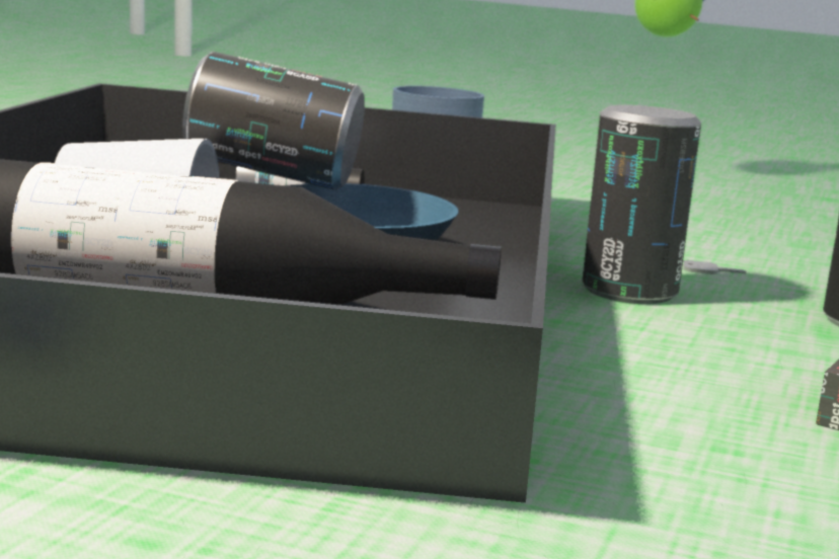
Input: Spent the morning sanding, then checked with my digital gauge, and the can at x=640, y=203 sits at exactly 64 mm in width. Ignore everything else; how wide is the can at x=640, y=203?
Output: 64 mm wide.
